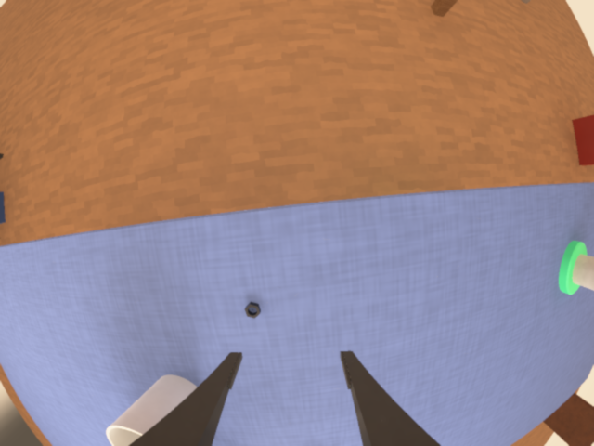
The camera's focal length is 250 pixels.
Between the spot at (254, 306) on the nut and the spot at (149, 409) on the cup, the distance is 150 mm.
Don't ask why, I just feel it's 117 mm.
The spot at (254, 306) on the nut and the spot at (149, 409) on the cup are 150 mm apart.
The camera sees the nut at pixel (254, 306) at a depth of 214 mm.
